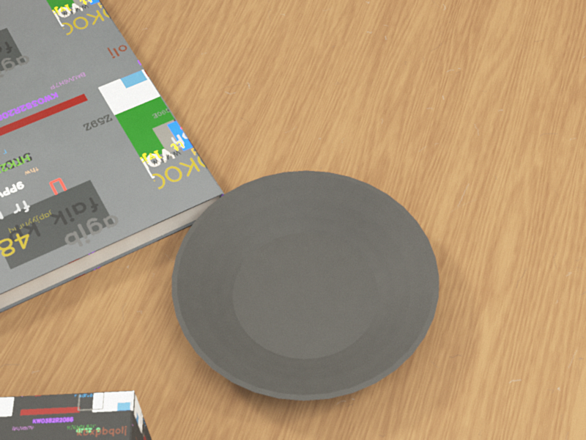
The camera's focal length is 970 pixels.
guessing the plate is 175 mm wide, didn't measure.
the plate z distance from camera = 554 mm
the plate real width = 146 mm
